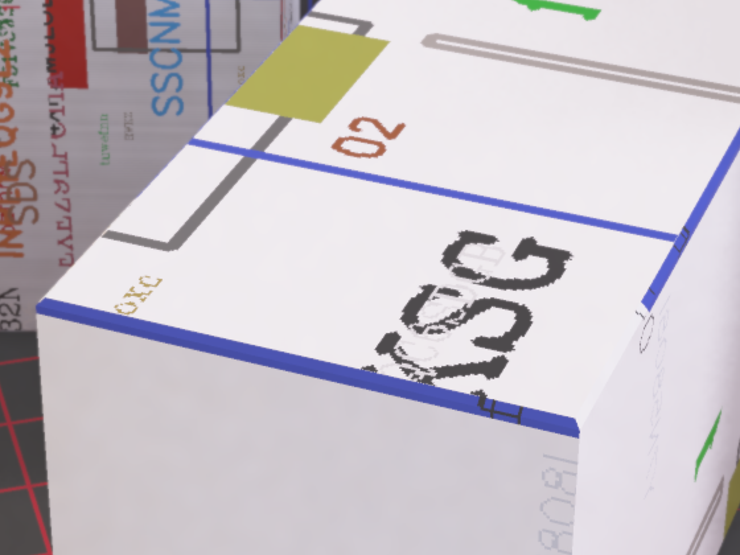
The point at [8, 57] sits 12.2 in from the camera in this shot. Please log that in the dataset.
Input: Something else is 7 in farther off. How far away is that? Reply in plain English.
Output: That comes to 19.2 in.
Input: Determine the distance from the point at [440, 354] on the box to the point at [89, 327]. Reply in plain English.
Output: The direct distance between the point at [440, 354] on the box and the point at [89, 327] works out to 1.2 in.
